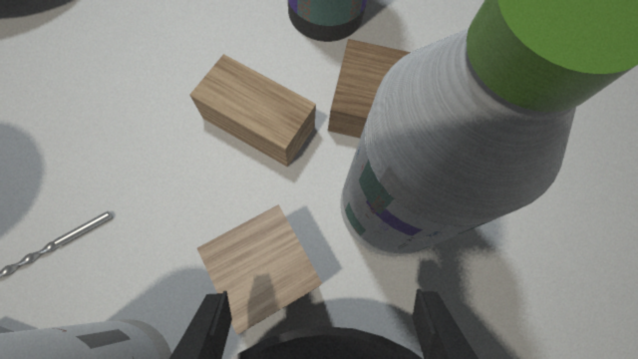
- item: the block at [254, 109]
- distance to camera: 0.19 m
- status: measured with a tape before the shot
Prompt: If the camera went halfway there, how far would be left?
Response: 0.095 m

